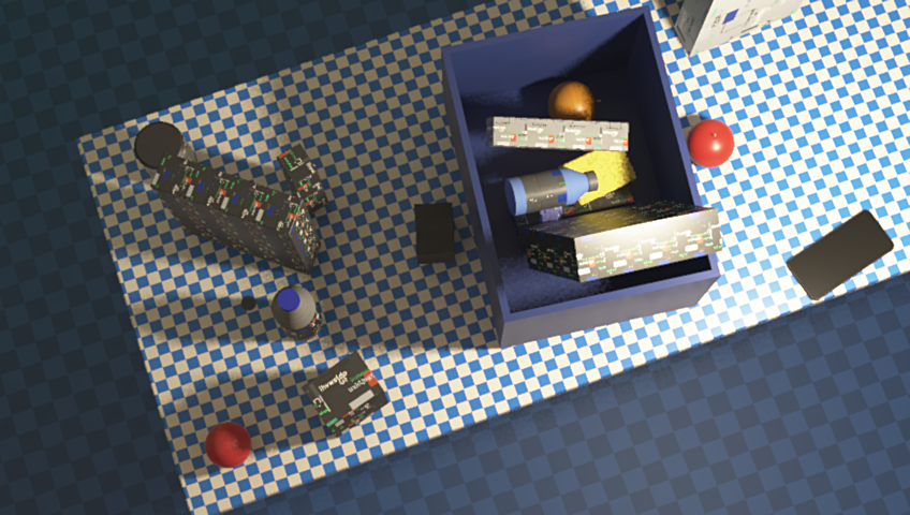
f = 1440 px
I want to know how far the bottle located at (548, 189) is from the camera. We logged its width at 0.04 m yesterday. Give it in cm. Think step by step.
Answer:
True span = 4.0 cm (your figure)
Opposite edges: (548, 171), (555, 207)
Apparent span = sqrt((555 - 548)**2 + (207 - 171)**2) = 37 px
Distance from the camera = focal length * true span / apparent span = 1440 * 4.0 / 37 = 155.7 cm
